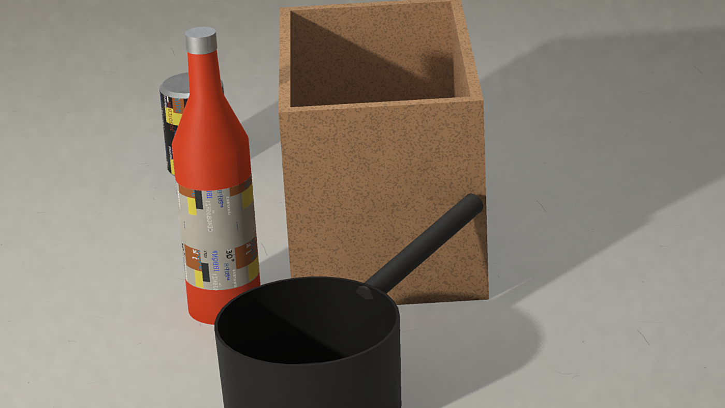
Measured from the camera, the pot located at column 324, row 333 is 1.96 m away.
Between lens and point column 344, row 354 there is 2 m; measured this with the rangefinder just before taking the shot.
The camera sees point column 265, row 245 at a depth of 2.26 m.
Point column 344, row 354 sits 2 m from the camera.
